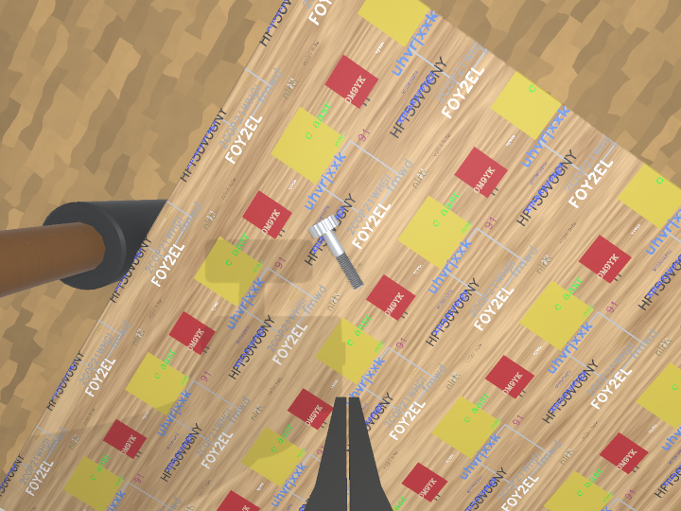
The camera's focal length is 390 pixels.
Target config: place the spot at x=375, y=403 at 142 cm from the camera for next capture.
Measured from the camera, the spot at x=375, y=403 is 43 cm away.
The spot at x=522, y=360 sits 41 cm from the camera.
